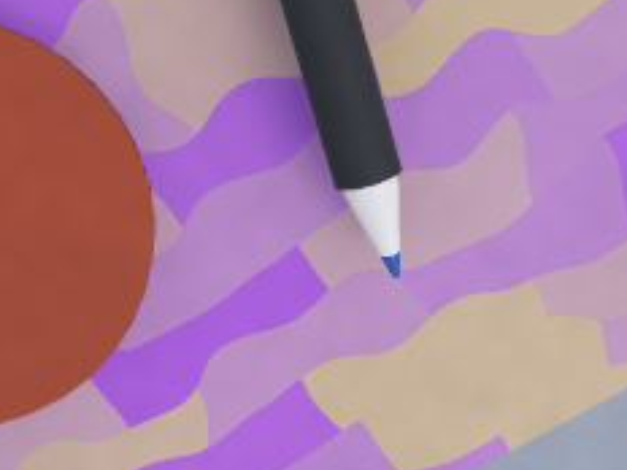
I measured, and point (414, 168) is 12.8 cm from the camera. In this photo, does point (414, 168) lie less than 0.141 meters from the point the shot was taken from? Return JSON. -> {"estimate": true}
